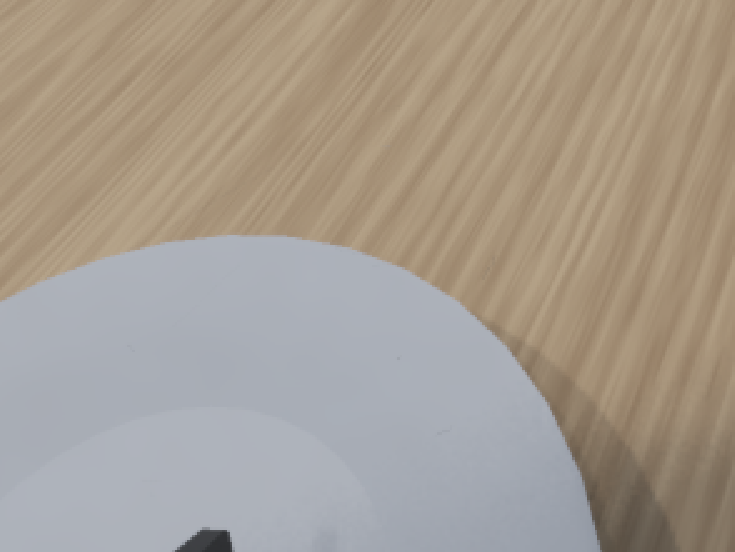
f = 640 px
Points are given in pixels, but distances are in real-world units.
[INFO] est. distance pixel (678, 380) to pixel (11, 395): 18 cm.
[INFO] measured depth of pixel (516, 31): 26 cm.
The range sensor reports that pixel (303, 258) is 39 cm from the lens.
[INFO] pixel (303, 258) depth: 39 cm.
